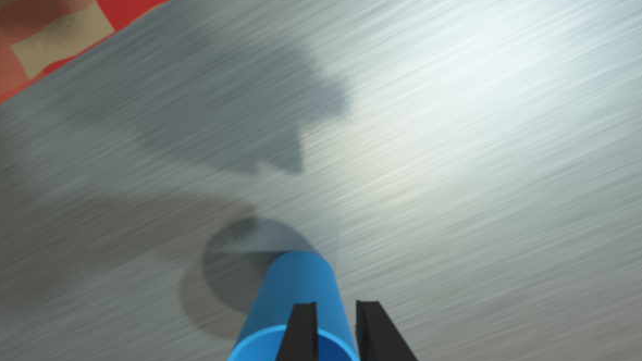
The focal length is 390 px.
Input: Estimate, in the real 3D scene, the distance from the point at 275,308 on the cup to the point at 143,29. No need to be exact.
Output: 7 in.
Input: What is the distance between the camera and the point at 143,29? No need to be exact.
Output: 9 in.
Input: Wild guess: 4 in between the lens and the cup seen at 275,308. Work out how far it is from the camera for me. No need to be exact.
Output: 8 in.
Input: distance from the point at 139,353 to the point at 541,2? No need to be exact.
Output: 15 in.
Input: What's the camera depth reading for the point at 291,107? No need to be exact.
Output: 10 in.
